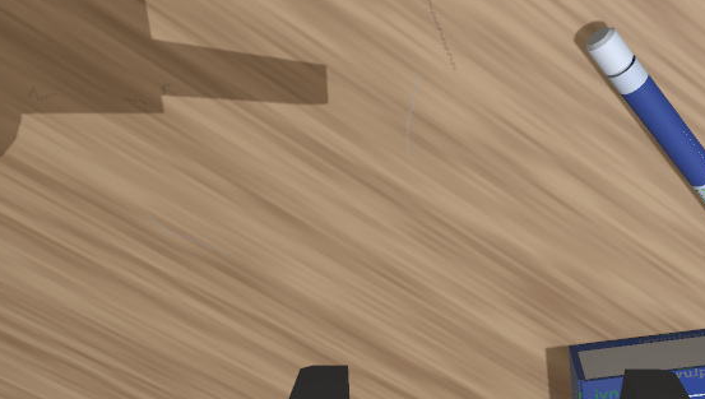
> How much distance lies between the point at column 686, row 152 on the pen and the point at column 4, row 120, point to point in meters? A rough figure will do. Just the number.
0.17
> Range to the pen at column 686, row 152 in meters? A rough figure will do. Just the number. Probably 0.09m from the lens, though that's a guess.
0.2
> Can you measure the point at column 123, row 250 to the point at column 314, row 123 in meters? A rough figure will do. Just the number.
0.07
